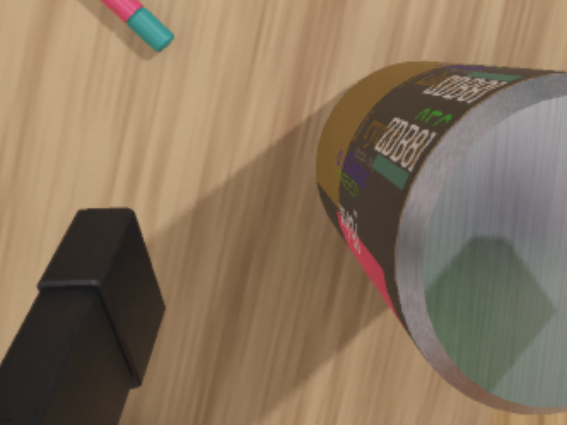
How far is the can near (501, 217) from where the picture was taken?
124mm
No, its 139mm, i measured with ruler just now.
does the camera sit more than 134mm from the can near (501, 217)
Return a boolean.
true
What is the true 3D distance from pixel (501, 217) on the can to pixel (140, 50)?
154mm
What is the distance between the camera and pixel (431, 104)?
160mm
